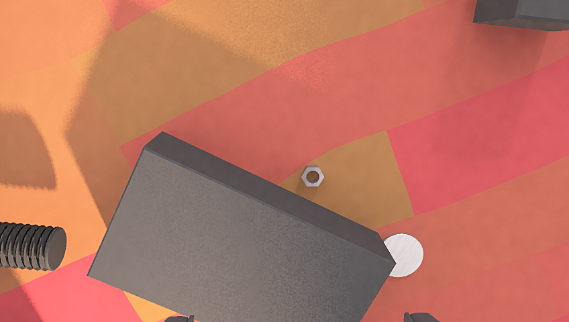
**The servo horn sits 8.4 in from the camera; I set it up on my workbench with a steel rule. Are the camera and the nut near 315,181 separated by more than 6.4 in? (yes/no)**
Yes.

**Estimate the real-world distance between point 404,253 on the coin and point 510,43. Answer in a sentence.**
Measured in 3D, the distance from point 404,253 on the coin to point 510,43 is 4.5 in.

